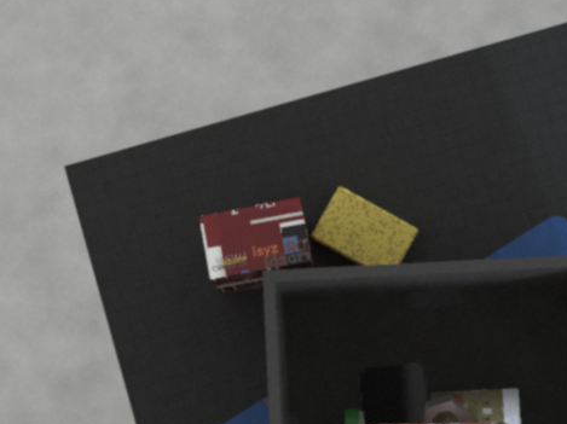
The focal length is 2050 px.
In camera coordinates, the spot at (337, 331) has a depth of 2.03 m.
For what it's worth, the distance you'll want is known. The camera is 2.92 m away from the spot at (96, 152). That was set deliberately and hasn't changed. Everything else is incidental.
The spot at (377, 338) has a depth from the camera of 2.02 m.
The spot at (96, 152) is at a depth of 2.92 m.
